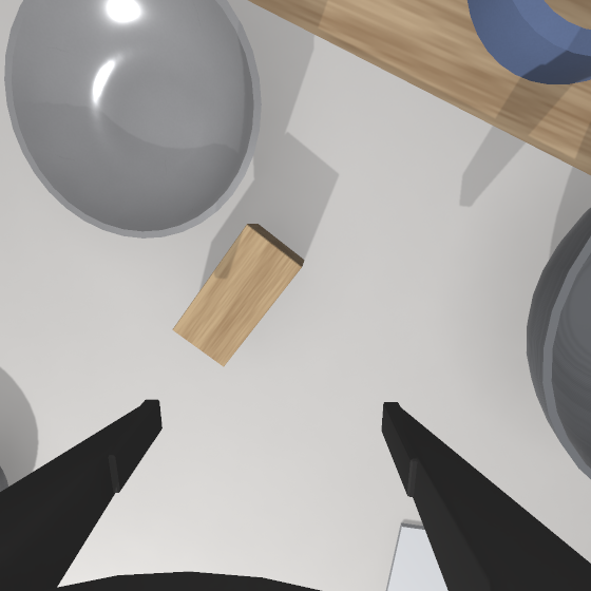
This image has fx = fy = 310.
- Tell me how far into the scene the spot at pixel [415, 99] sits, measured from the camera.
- 142 millimeters
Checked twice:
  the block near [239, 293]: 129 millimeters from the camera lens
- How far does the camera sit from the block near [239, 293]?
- 129 millimeters
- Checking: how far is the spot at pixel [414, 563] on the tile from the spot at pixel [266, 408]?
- 129 millimeters
